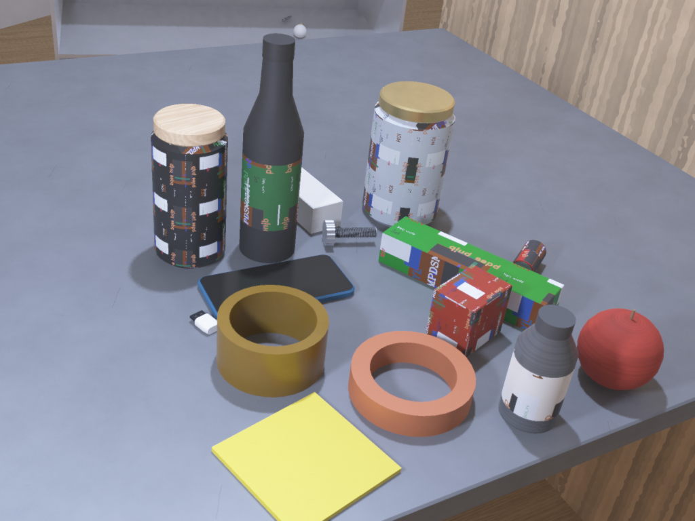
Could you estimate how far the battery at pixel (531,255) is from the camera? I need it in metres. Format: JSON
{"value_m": 0.882}
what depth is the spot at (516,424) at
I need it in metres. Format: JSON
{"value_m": 0.696}
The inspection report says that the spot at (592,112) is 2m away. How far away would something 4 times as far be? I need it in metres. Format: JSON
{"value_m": 8}
